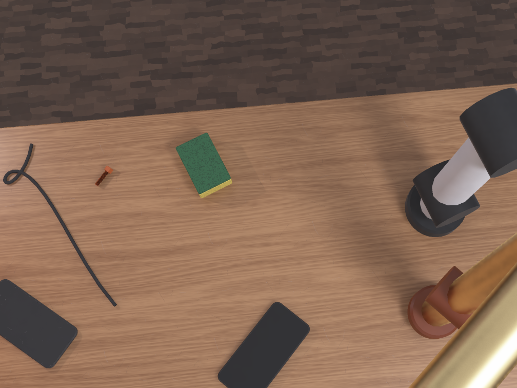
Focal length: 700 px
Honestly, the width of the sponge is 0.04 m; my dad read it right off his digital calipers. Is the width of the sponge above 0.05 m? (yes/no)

No.

